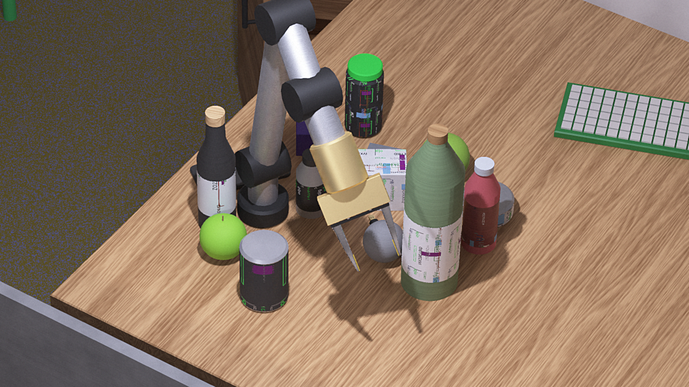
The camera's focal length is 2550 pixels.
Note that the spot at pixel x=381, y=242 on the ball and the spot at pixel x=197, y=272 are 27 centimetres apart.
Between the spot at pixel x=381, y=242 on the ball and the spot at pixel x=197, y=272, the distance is 27 centimetres.
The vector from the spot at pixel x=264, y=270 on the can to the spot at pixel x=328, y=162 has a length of 22 centimetres.
